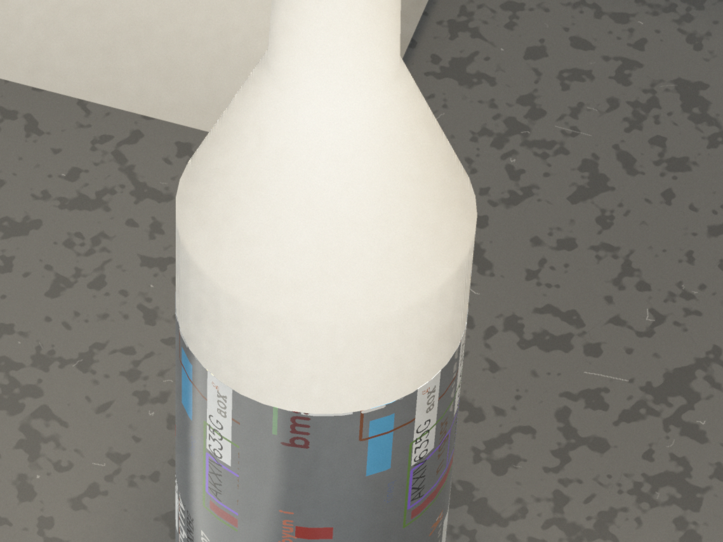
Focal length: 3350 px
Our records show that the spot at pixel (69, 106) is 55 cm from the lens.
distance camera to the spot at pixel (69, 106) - 55 cm
